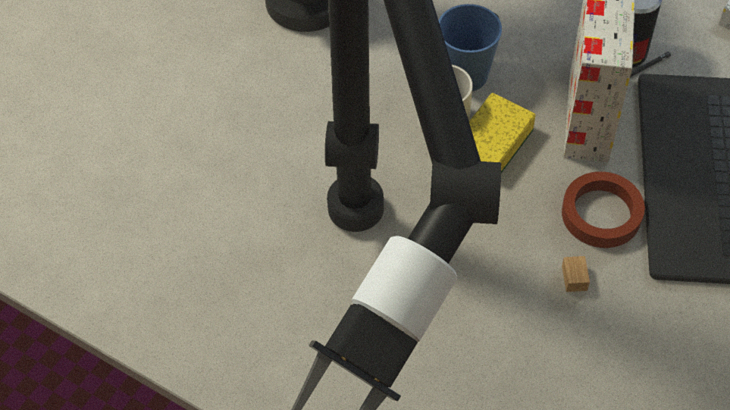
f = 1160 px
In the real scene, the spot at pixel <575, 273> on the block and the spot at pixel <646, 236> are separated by 12 cm, point to point.
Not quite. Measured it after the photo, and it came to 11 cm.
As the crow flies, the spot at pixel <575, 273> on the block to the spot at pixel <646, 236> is 11 cm.
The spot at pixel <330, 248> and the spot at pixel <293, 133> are 18 cm apart.
